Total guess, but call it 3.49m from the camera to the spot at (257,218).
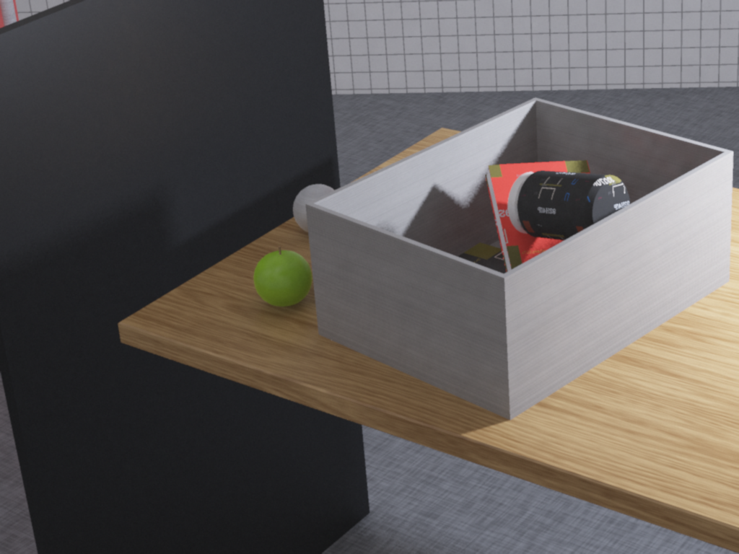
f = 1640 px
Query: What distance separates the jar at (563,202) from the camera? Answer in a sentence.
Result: The camera is 1.83m from the jar at (563,202).
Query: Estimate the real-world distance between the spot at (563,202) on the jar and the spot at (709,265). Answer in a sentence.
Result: That's roughly 0.22m.
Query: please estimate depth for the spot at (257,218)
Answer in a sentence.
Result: It's about 2.52m away.
